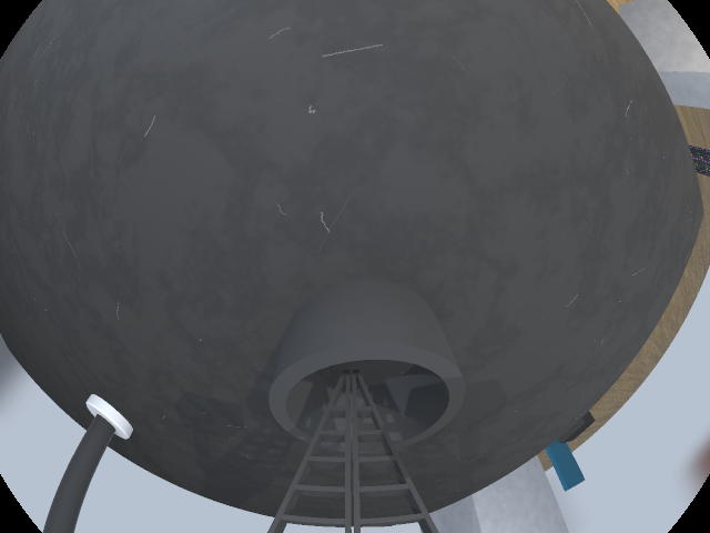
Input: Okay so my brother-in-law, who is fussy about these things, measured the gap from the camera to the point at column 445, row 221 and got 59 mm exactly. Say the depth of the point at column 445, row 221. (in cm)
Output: 5.9 cm
